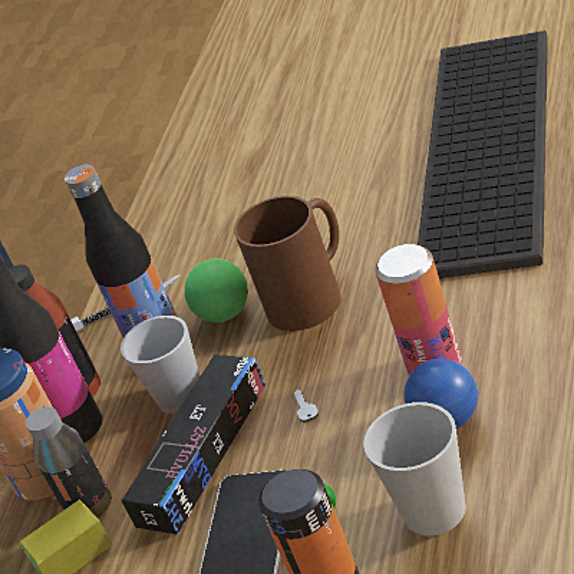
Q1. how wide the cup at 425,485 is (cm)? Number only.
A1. 6.8

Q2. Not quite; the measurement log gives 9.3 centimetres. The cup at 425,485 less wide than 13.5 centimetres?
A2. Yep

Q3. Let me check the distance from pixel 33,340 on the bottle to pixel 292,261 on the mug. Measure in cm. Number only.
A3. 36

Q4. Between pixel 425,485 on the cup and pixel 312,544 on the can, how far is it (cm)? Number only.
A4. 15.5

